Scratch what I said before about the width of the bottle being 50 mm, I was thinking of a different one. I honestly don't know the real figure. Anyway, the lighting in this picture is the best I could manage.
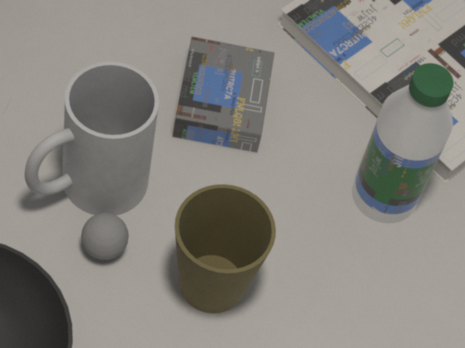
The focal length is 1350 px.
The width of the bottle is 53 mm.
